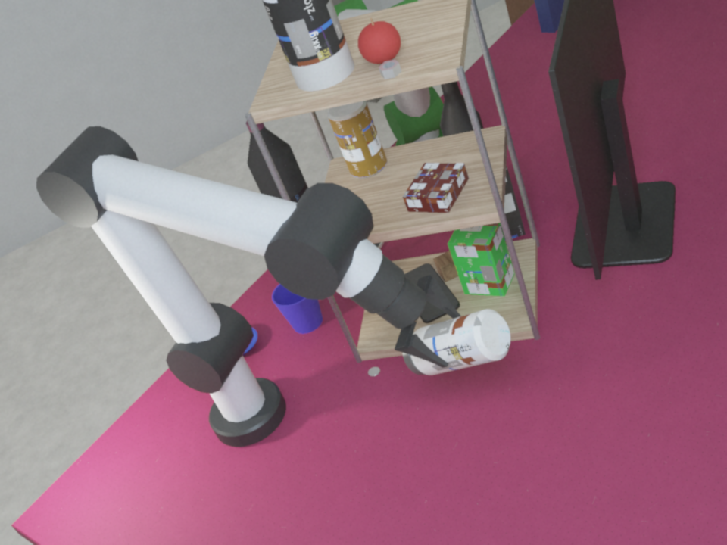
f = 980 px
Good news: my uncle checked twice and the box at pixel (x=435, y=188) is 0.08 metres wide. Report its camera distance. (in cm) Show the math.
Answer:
Actual span ≈ 8.0 cm (from the question)
Edge pixels: (408, 188), (463, 188)
Apparent span = 463 − 408 = 55 px
Depth = focal length × actual span ÷ apparent span = 980 × 8.0 ÷ 55 = 142.5 cm
